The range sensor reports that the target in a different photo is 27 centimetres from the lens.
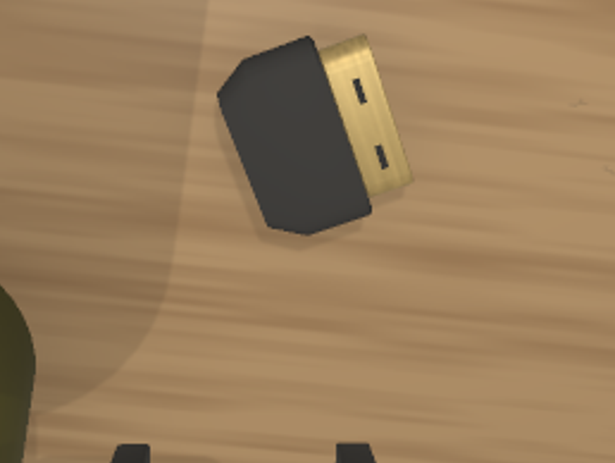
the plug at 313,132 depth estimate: 15 centimetres
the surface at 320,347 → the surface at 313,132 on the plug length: 5 centimetres
